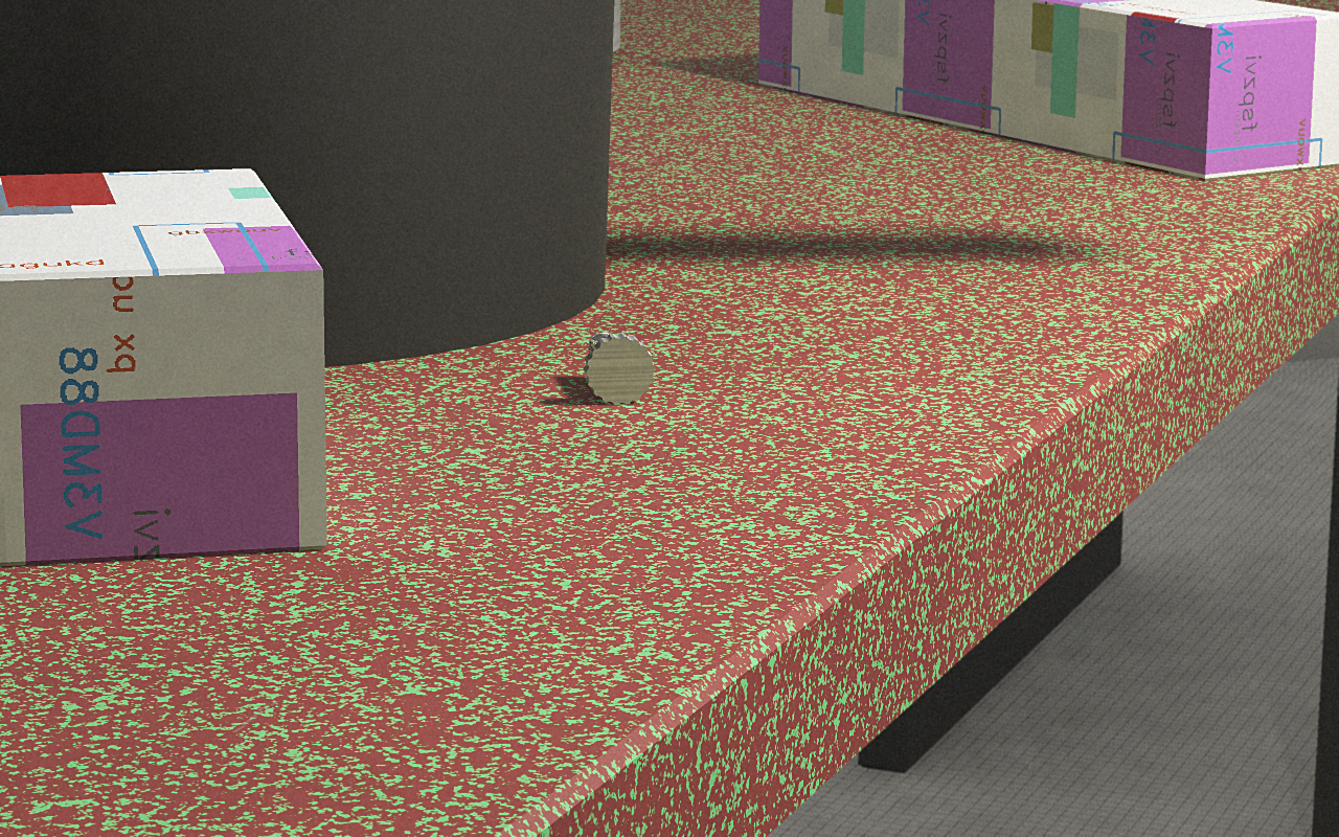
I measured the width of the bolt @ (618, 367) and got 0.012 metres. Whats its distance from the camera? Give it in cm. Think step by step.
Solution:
True span = 1.2 cm (your figure)
Edge pixels: (584, 368), (655, 368)
Span in pixels = 655 − 584 = 71 px
Focal length ≈ 3410 px
Distance = focal length × true span ÷ span in pixels = 3410 × 1.2 ÷ 71 = 57.6 cm
